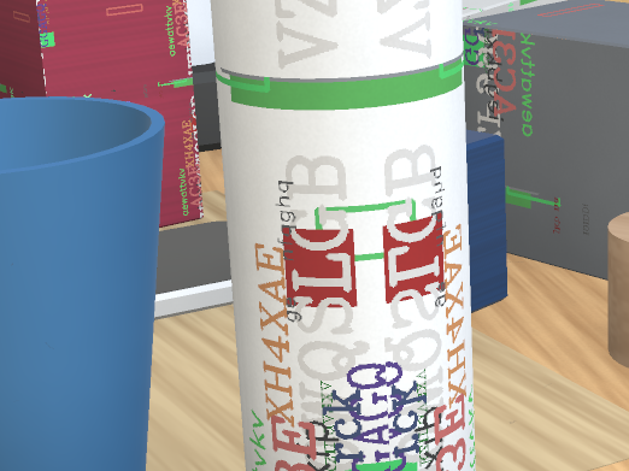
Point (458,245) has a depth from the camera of 349 mm.
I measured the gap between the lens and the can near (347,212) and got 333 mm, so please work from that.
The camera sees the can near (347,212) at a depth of 333 mm.
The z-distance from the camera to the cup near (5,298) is 350 mm.
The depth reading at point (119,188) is 356 mm.
